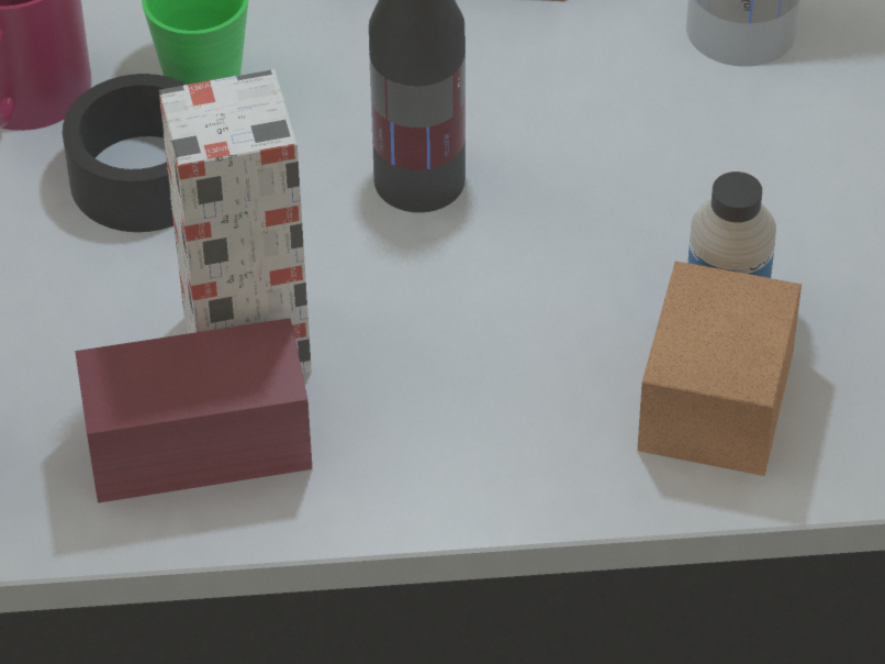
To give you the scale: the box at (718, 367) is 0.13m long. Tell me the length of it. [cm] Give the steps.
Actual size = 13.0 cm (as stated)
So the length is 13.0 cm.
